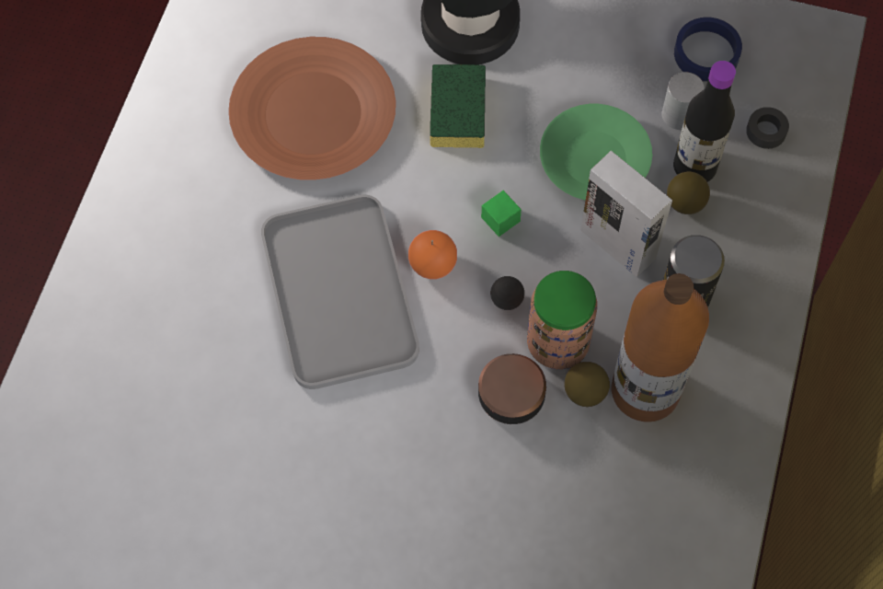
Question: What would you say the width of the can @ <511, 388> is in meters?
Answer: Something like 0.08 metres.

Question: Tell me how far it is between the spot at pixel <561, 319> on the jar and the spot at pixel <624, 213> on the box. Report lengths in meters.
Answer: Straight line: 0.17 metres.

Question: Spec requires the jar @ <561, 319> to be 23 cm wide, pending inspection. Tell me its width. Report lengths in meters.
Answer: My estimate is 0.08 metres.

